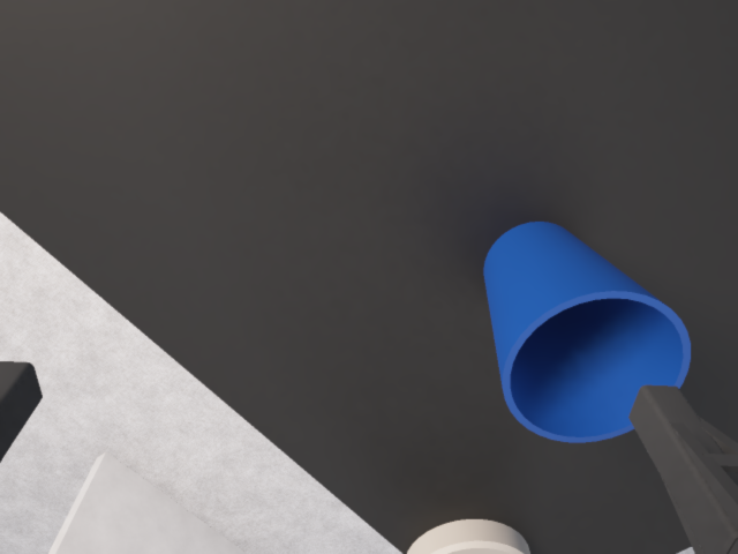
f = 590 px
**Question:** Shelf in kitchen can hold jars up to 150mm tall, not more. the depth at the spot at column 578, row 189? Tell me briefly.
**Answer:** Relative to the camera, the spot at column 578, row 189 sits at a depth of 291mm.

